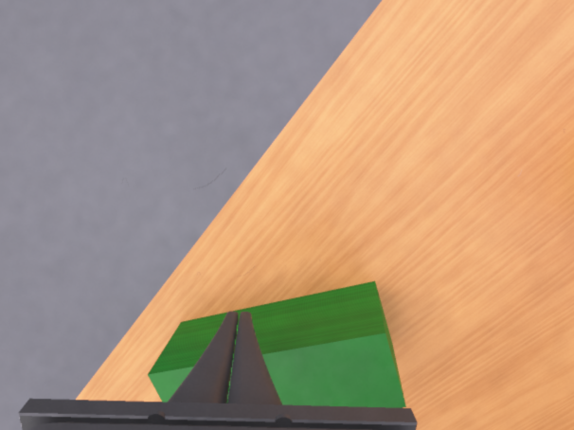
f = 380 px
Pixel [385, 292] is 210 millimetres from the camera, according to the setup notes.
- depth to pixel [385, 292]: 210 millimetres.
